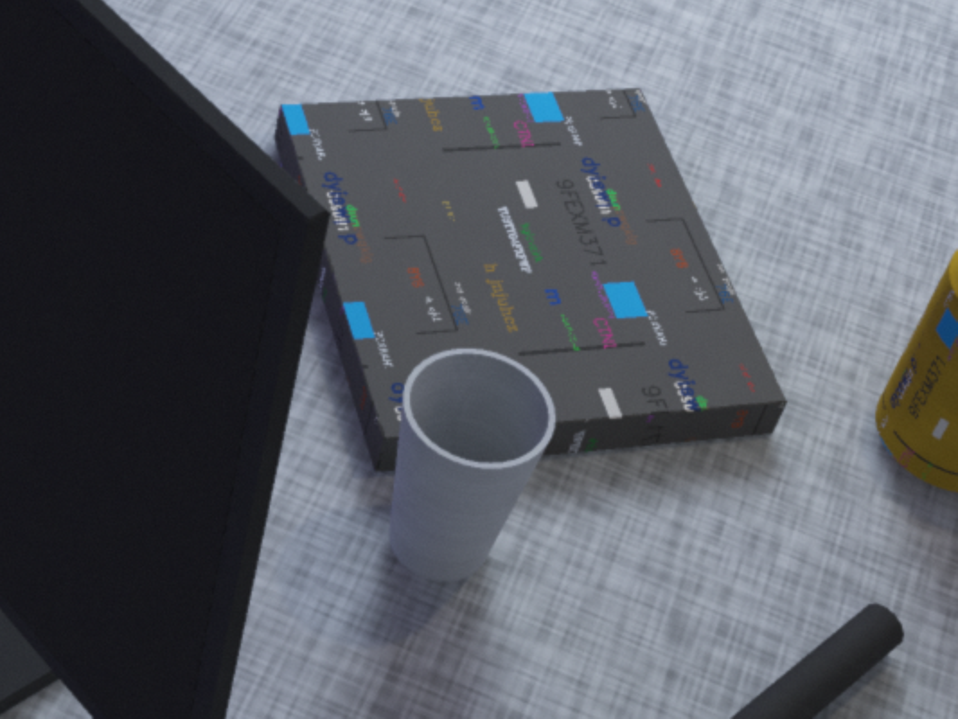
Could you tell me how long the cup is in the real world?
116 mm
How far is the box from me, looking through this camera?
1195 mm
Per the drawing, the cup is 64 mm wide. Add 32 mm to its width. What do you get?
96 mm
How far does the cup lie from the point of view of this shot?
1064 mm
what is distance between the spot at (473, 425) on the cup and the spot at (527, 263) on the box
154 mm
